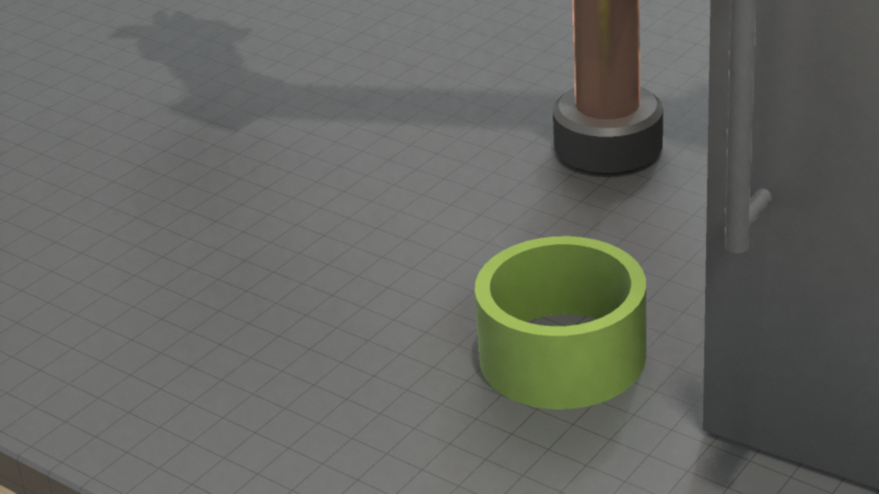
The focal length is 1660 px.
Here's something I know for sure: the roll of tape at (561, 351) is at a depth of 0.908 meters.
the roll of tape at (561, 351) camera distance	0.908 meters
